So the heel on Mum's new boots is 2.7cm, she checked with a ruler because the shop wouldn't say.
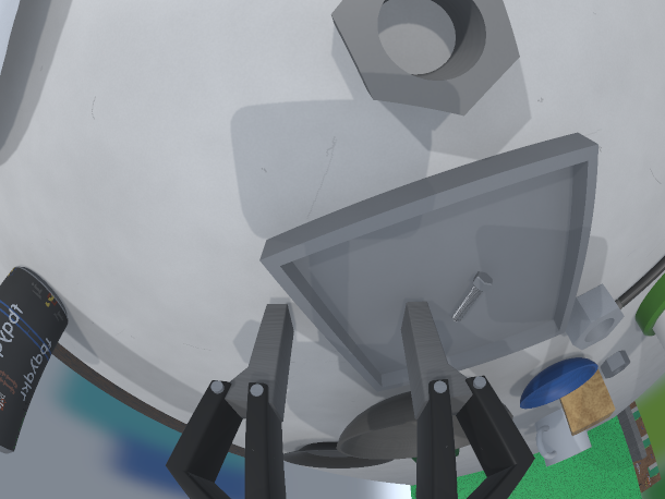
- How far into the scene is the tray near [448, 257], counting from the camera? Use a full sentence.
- The depth at the tray near [448, 257] is 10.9cm.
